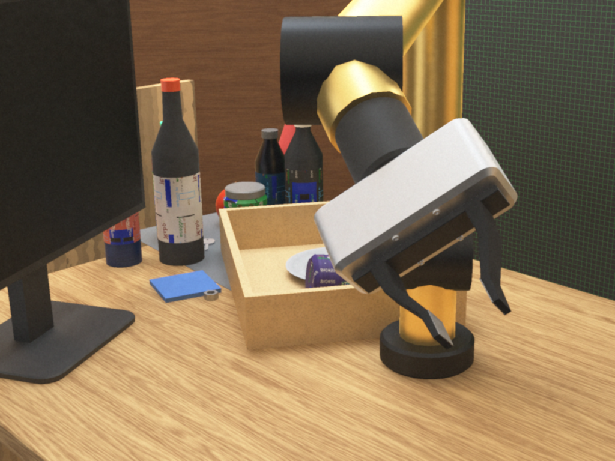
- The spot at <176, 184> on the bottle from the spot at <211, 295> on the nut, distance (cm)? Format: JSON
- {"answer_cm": 20.9}
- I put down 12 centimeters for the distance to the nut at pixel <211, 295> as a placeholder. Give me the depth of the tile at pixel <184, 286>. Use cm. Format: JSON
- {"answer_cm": 141.5}
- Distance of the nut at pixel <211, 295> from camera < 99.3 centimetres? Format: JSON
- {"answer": false}
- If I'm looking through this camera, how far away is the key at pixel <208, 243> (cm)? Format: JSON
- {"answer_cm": 161.4}
